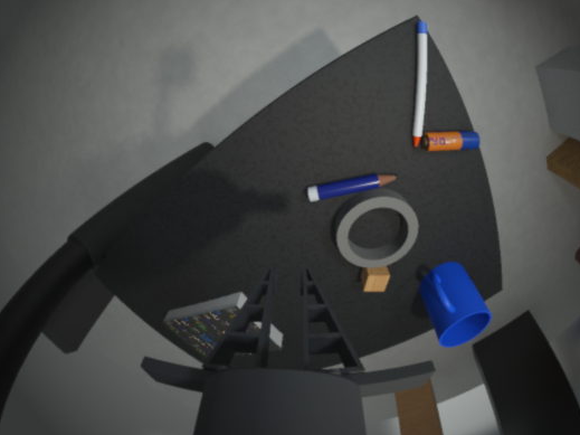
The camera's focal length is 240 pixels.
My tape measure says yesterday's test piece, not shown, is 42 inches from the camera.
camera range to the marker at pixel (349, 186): 10.2 inches
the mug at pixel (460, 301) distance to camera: 10 inches
